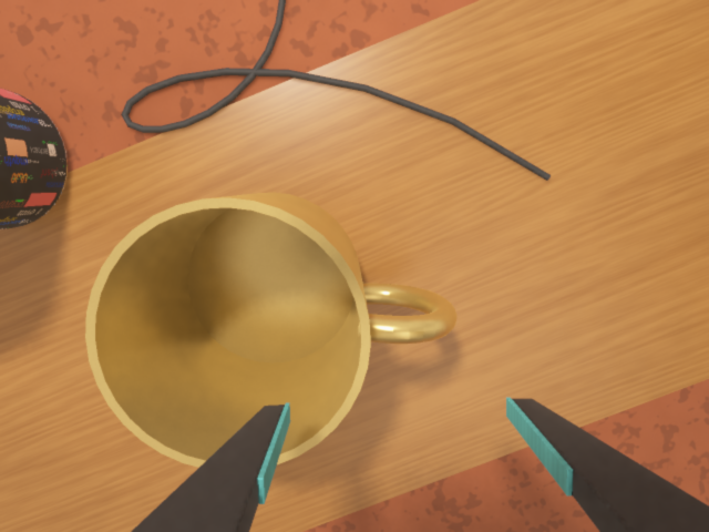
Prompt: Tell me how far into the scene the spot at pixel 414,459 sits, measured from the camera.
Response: The depth of the spot at pixel 414,459 is 27.7 cm.

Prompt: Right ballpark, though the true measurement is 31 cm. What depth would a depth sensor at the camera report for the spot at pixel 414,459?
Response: The distance between the lens and the spot at pixel 414,459 is 31 cm.

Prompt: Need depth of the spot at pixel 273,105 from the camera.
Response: The distance from the camera to the spot at pixel 273,105 is 27.5 cm.

